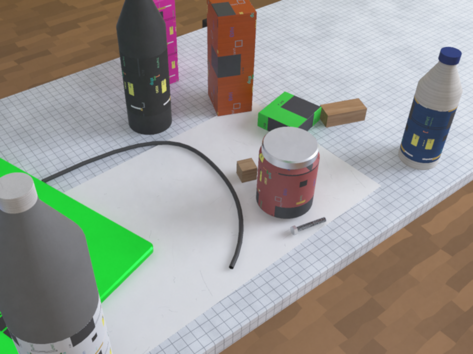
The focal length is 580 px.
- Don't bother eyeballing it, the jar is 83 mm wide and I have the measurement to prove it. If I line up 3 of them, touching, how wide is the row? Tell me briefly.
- That comes to 249 mm.
